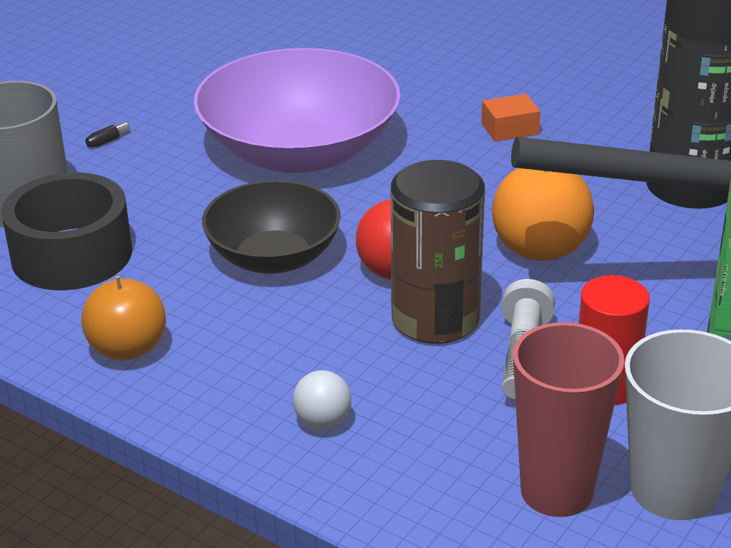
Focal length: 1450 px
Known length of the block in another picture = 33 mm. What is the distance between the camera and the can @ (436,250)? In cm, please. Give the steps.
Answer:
True size ~ 13.3 cm
Opposite edges: (437, 160), (437, 343)
Apparent size = 343 - 160 = 183 px
Depth = focal length * true size / apparent size = 1450 * 13.3 / 183 = 105.4 cm
